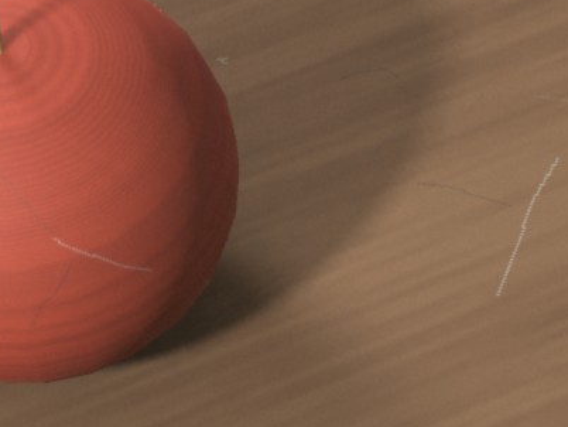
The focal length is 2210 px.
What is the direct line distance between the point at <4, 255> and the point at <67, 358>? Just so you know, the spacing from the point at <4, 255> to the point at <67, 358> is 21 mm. 21 mm.
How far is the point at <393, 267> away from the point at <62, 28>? Approximately 70 mm.
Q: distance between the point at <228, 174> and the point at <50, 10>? Approximately 34 mm.
